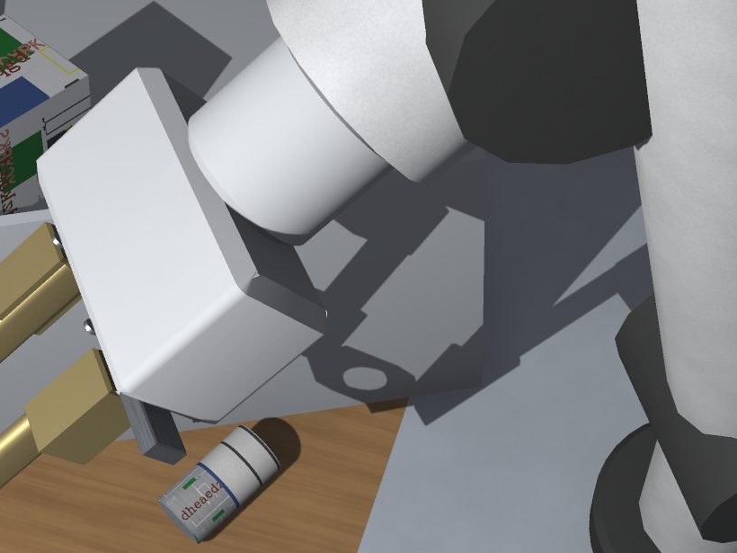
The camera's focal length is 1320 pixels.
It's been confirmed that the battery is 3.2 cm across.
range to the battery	70.5 cm
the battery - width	3.2 cm
